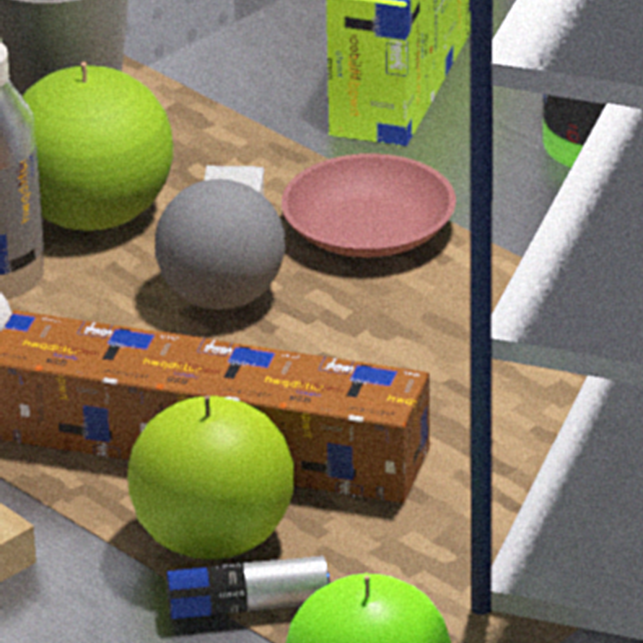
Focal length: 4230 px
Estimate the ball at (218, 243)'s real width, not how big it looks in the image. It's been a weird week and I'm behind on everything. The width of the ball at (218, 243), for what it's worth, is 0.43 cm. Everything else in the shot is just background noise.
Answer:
It looks closer to 6 cm, so I'd double-check that 0.43 cm.
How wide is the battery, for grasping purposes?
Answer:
2 cm
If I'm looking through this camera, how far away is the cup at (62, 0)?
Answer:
213 cm
